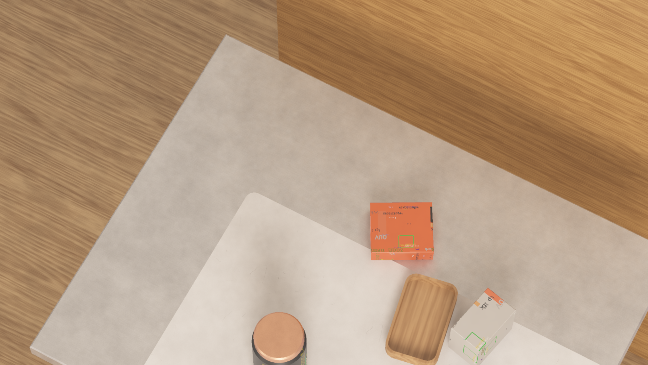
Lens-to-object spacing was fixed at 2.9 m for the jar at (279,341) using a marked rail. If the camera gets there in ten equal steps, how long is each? 0.29 m
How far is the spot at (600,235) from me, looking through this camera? 3.12 m
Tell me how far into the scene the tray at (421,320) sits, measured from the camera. 3.07 m
